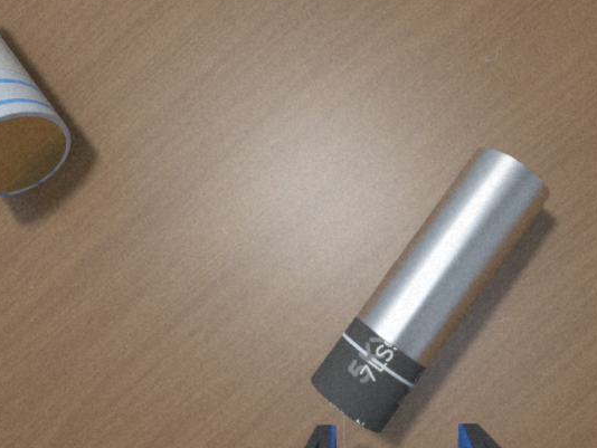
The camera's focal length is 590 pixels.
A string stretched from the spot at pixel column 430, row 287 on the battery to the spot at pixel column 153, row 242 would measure 85 mm.
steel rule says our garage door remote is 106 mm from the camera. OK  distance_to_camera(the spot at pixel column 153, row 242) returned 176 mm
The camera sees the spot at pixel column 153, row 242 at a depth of 176 mm.
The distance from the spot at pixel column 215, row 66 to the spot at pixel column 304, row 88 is 30 mm.
